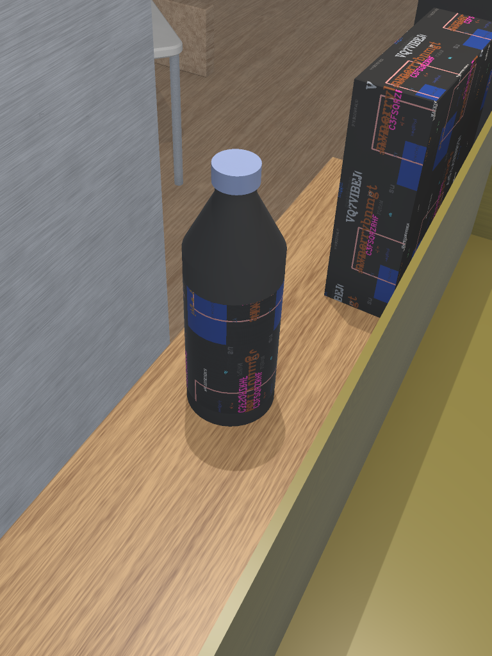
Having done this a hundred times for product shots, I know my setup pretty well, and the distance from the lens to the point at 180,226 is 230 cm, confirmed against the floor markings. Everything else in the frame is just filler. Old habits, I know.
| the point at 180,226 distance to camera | 230 cm |
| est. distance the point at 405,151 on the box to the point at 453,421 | 21 cm |
